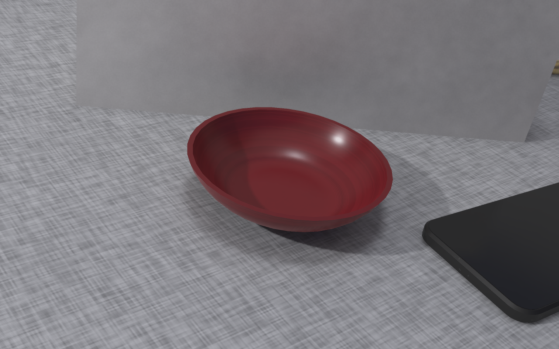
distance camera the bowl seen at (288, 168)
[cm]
41.1 centimetres.
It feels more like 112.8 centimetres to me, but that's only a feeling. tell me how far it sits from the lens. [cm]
41.1 centimetres.
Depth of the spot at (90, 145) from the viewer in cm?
40.5 centimetres.
